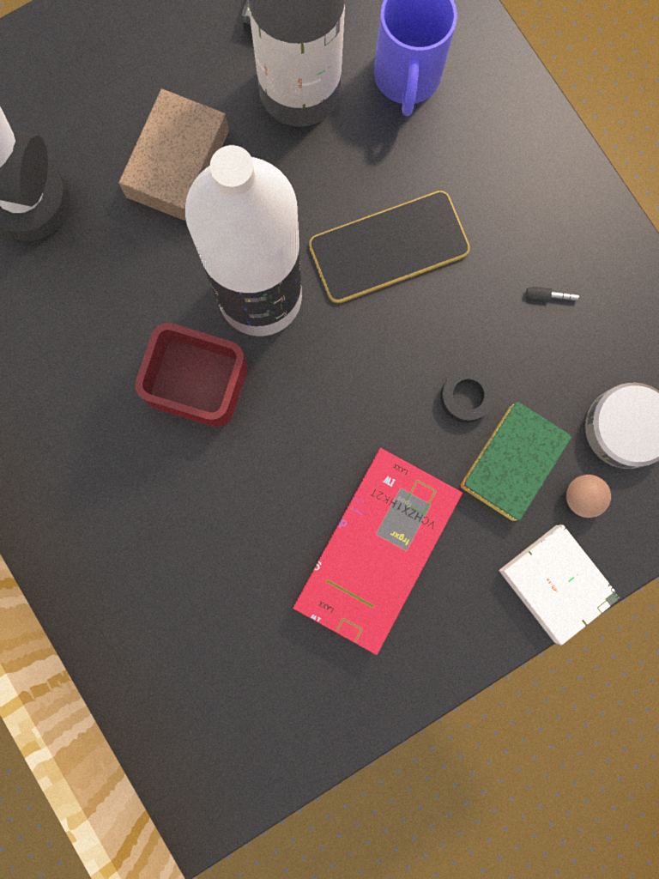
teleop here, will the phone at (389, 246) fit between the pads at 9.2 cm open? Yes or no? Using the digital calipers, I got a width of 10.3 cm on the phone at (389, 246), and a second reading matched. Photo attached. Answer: No
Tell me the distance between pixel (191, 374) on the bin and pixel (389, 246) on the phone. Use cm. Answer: 33.1 cm
